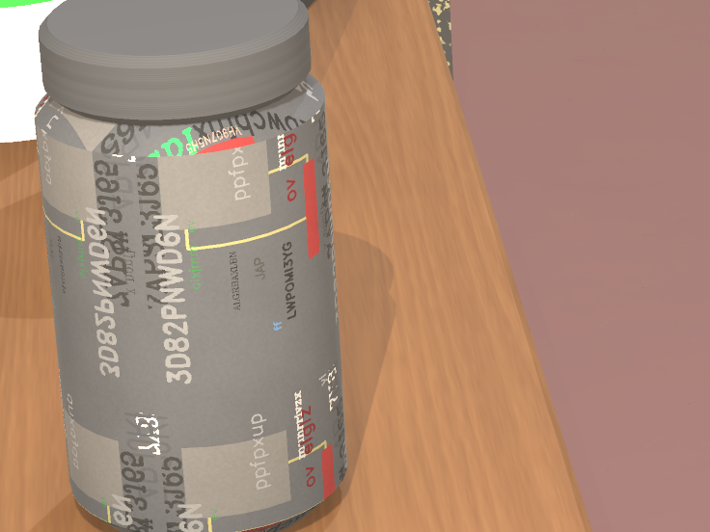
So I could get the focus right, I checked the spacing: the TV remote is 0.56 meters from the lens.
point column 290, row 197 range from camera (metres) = 0.689
